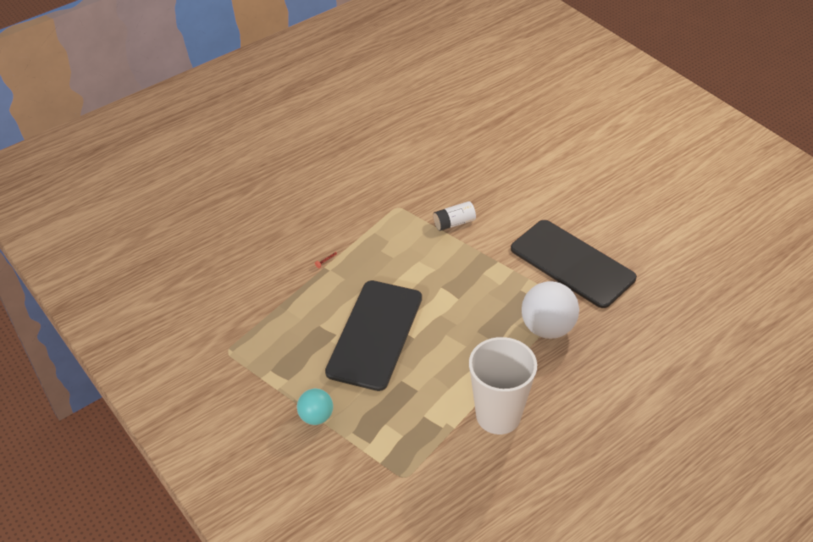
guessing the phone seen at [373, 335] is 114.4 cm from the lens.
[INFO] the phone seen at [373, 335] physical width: 7.5 cm.
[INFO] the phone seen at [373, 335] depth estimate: 119.5 cm.
